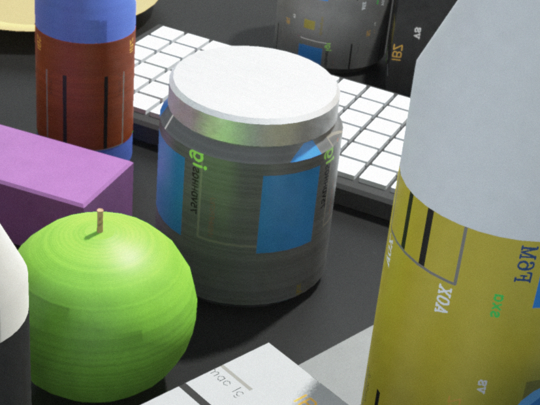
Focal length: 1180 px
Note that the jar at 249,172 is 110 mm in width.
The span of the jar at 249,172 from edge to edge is 110 mm.
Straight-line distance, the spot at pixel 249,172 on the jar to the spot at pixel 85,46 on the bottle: 195 mm.
